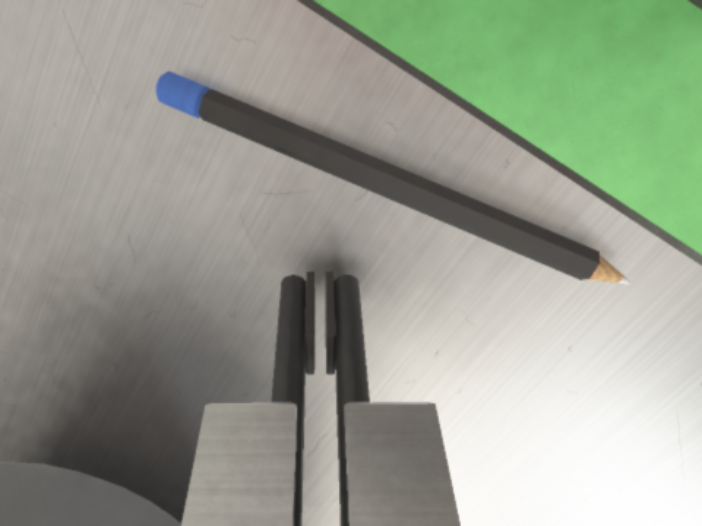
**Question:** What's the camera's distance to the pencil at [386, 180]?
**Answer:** 10.9 cm

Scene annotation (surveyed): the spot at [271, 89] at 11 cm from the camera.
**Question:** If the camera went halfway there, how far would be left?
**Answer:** 5.5 cm

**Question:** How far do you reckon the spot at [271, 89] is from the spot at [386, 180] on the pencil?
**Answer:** 3.4 cm

